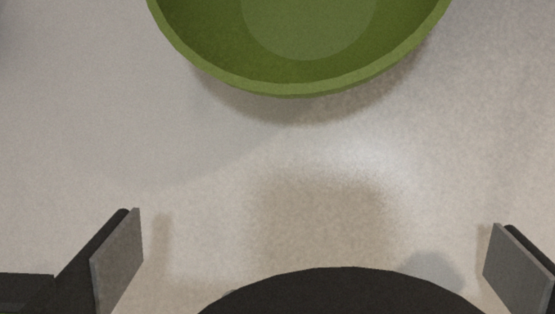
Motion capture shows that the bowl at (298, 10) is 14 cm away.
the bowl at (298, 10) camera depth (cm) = 14
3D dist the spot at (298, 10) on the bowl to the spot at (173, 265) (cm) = 10
